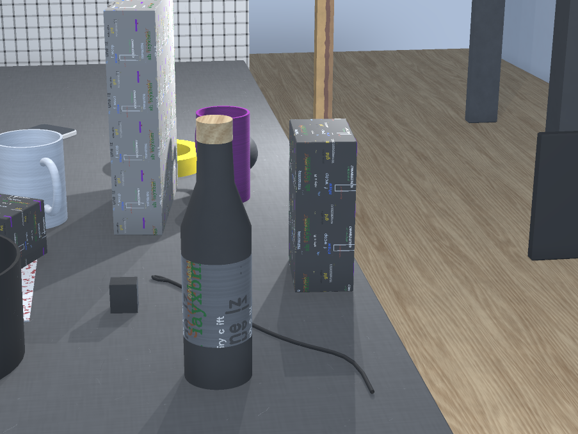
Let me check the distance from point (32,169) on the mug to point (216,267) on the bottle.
18.1 in
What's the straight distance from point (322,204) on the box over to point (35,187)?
14.9 in
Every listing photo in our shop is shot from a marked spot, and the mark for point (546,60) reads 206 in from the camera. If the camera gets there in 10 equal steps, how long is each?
20.6 in
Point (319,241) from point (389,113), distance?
140.7 in
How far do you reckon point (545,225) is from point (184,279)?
89.4 in
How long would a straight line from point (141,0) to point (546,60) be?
164.6 in
